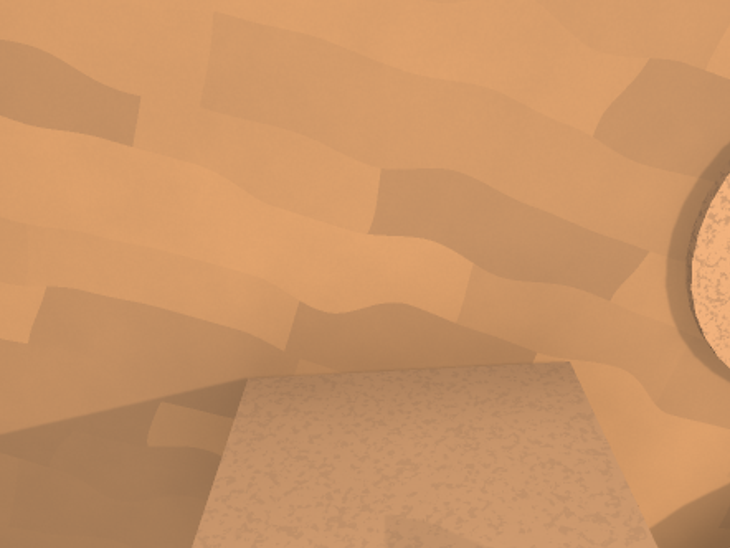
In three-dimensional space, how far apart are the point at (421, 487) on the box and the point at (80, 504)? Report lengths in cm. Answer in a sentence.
I'd say 13.2 centimetres.

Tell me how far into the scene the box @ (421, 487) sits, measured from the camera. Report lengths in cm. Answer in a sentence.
I'd estimate 16.2 centimetres.

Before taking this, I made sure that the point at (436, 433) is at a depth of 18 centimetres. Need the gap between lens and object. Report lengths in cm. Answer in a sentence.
That's 18 centimetres.

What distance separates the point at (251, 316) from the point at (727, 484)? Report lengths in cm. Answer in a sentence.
It comes to 16.2 centimetres.

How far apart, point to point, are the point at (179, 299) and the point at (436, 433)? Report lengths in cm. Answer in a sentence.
I get 8.3 centimetres.

